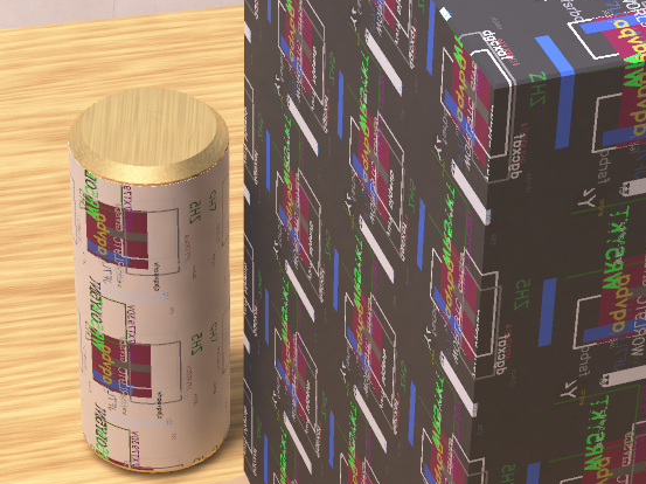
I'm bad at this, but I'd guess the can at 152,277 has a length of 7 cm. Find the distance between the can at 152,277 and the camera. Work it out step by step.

Physical span ≈ 13.9 cm
Edge pixels: (147, 88), (156, 472)
Span in the image = sqrt((156 - 147)^2 + (472 - 88)^2) = 384 px
Focal length ≈ 2750 px
Distance from the camera = focal length * physical span / span in the image = 2750 * 13.9 / 384 = 99.5 cm
